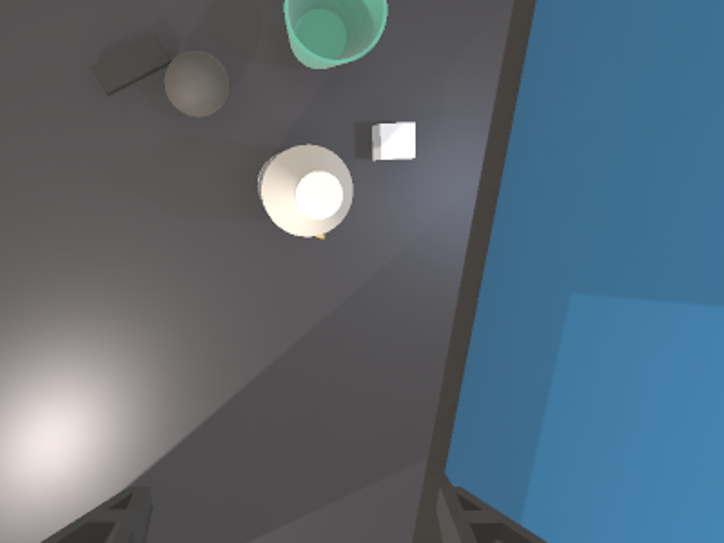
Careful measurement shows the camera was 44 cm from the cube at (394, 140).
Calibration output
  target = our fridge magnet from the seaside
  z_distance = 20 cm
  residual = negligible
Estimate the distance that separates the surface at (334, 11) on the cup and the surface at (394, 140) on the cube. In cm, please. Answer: 11.4 cm
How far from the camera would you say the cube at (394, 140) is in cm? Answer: 44 cm
